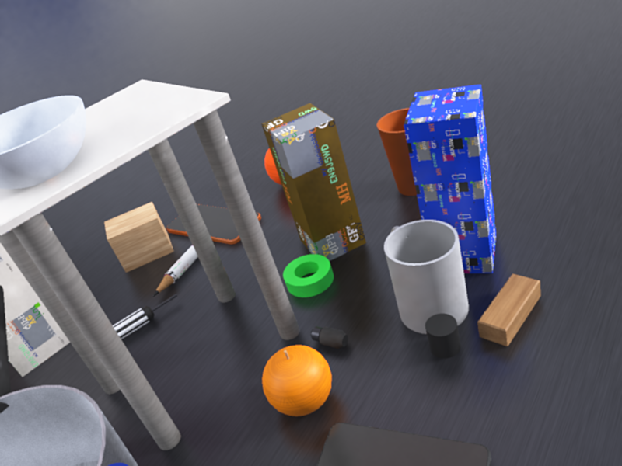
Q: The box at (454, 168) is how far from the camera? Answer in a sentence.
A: The camera is separated from the box at (454, 168) by 599 millimeters.
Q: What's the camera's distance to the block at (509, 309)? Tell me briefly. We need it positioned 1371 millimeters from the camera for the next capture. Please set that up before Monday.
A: The depth at the block at (509, 309) is 585 millimeters.
